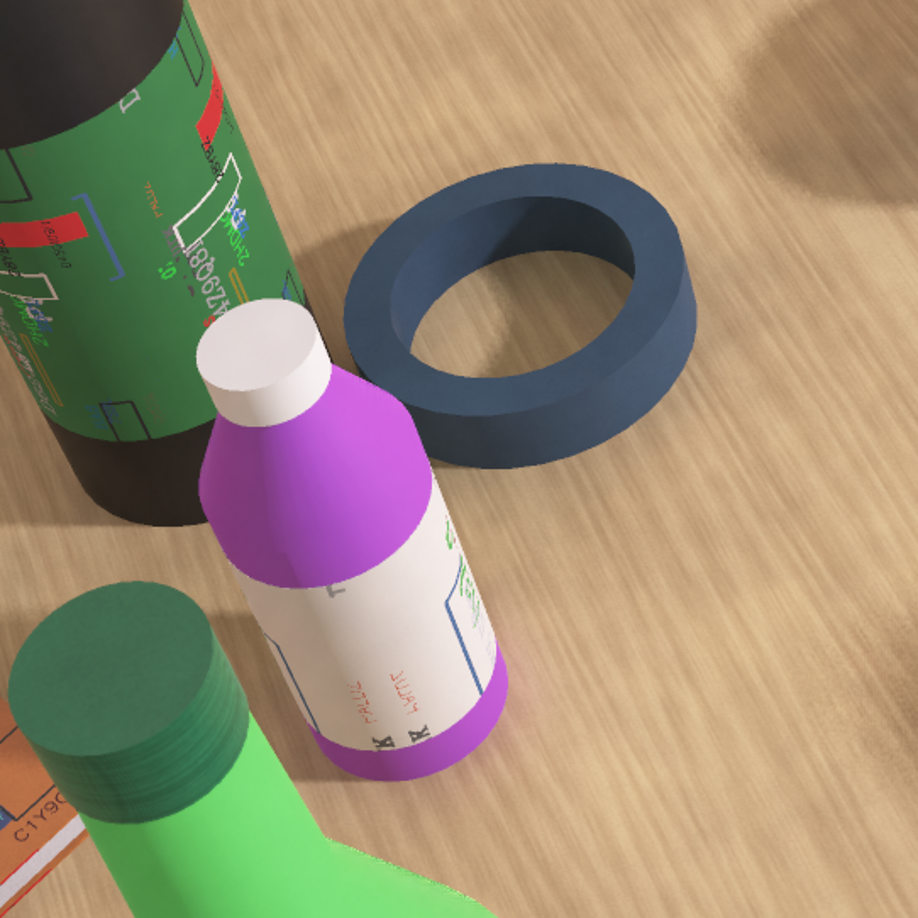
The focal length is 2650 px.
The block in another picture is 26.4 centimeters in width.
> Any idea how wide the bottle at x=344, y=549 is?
Around 5.5 centimeters, I'd say.
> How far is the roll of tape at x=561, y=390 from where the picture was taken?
Its depth is about 76.6 centimeters.
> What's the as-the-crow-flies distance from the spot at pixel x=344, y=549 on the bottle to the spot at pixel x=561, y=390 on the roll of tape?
roughly 13.9 centimeters
